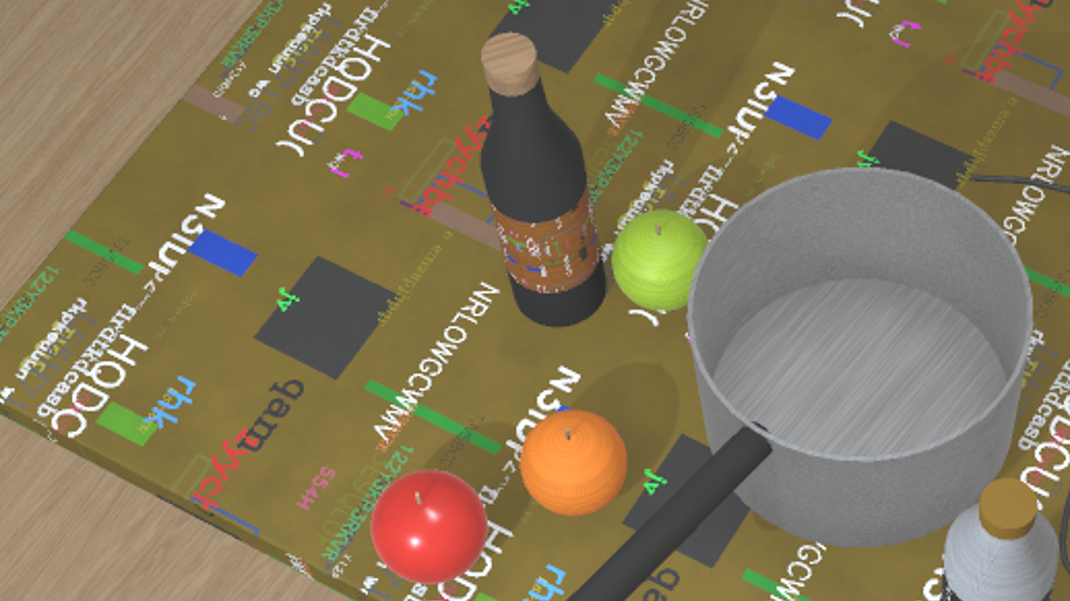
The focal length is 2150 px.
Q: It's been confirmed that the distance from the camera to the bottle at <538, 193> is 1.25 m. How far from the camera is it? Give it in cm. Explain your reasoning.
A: Depth = 125.0 cm (given)
There's nothing to calculate: the depth is 125.0 cm.
